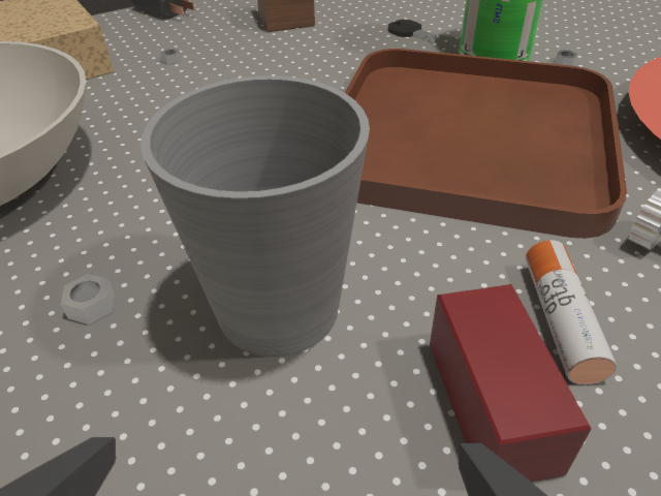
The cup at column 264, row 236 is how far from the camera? The depth is 18.2 cm.
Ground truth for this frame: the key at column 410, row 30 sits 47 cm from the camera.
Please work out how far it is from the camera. It's 47 cm away.
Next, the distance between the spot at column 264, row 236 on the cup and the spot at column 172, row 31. It comes to 37.2 cm.
